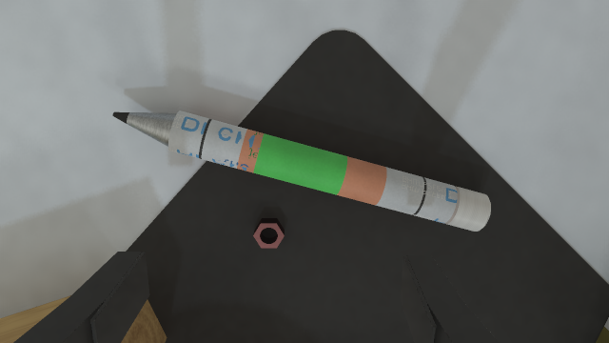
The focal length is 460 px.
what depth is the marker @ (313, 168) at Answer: around 147 millimetres
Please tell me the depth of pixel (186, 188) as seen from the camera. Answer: around 163 millimetres
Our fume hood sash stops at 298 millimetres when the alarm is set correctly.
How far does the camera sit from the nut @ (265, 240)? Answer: around 166 millimetres
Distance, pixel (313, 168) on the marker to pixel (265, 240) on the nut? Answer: around 36 millimetres
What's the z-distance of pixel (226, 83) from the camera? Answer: around 153 millimetres
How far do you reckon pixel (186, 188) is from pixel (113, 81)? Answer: around 43 millimetres
